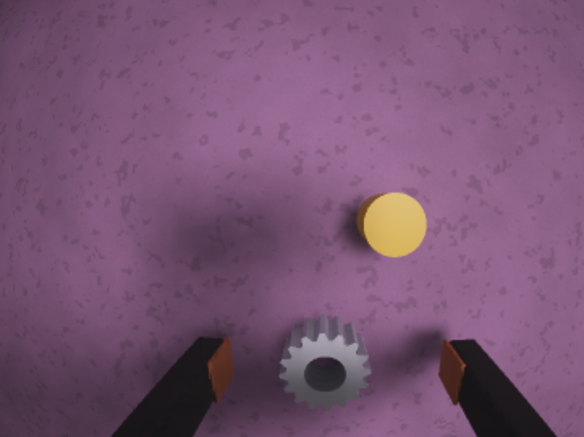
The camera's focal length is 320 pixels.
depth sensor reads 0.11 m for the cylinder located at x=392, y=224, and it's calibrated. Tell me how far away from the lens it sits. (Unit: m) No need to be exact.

0.11

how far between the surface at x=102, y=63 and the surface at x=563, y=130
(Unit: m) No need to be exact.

0.25

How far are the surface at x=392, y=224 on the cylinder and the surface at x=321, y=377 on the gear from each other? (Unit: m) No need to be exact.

0.08

